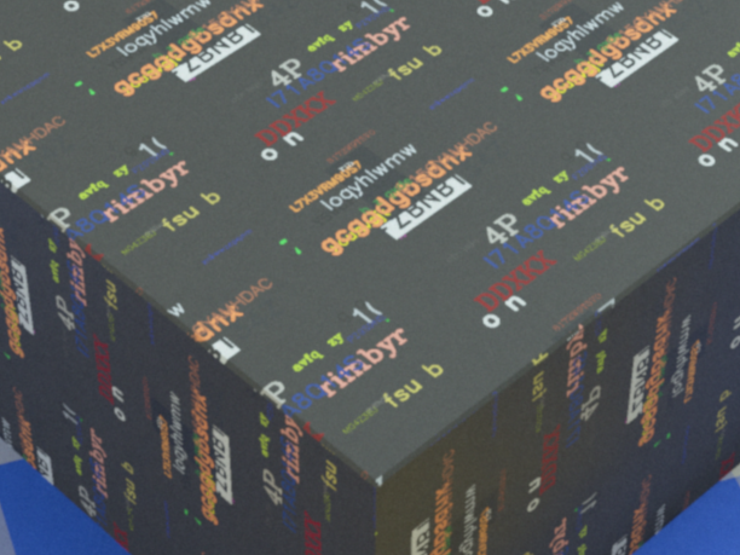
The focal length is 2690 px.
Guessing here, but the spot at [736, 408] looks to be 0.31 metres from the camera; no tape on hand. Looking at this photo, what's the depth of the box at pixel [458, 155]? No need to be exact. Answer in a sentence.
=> It's roughly 0.52 metres from the lens.
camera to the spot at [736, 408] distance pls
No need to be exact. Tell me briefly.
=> 0.57 metres or so.
